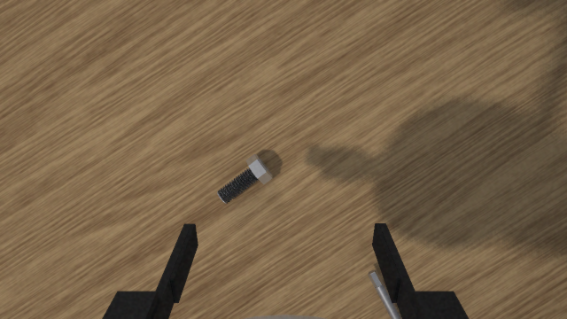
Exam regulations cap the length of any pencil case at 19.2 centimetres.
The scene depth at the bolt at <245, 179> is 24.6 centimetres.
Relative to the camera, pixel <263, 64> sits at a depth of 26.5 centimetres.
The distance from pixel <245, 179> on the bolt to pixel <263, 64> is 8.8 centimetres.
